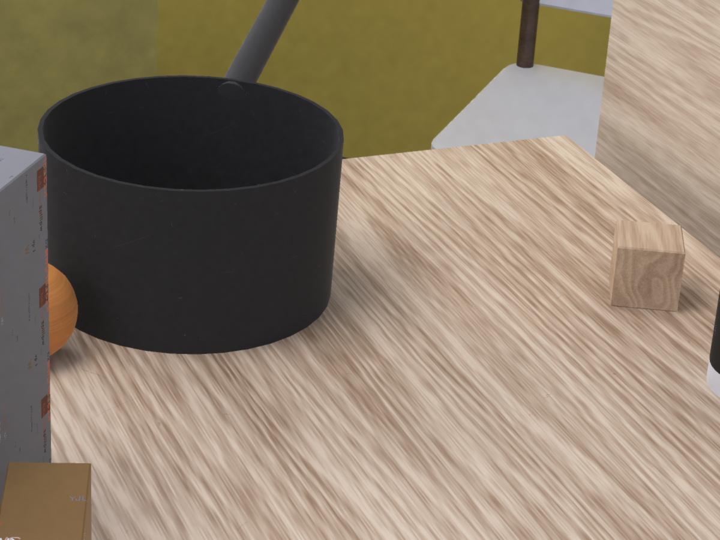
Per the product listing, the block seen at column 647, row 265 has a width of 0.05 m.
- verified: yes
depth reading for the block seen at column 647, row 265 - 1.35 m.
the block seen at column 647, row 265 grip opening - 0.05 m.
